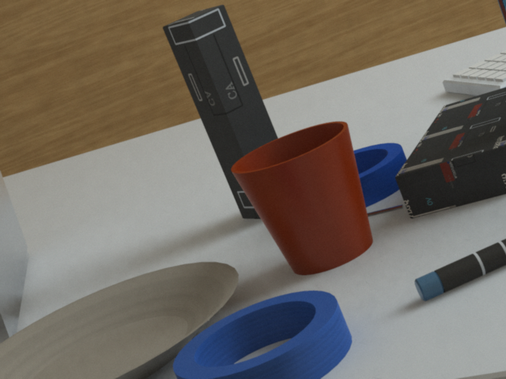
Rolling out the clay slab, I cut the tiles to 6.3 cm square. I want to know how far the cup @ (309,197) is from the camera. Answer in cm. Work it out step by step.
Real size ≈ 7.3 cm
Edges: (262, 220), (360, 181)
Size in pixels = √((360 − 262)² + (220 − 181)²) = 105 px
Focal length ≈ 1210 px
Distance = focal length × real size ÷ size in pixels = 1210 × 7.3 ÷ 105 = 84.1 cm
